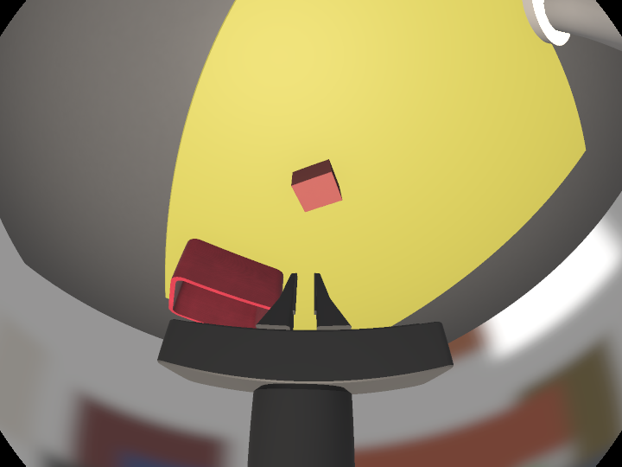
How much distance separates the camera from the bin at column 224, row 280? I'd say 29.3 cm.
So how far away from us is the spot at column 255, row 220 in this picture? 29 cm or so.
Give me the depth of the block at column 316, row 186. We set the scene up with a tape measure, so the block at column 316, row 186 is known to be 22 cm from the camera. No need to estimate: it's 22 cm.
